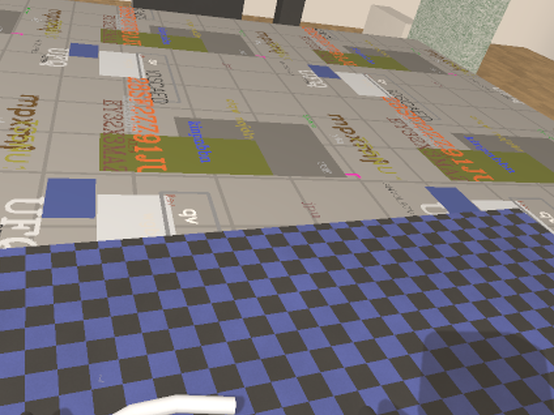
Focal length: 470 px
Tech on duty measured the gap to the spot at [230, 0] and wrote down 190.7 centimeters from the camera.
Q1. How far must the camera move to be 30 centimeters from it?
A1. 160.7 centimeters

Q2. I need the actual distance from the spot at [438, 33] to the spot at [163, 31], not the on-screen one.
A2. 151.4 centimeters

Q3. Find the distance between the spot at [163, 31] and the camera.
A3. 59.4 centimeters

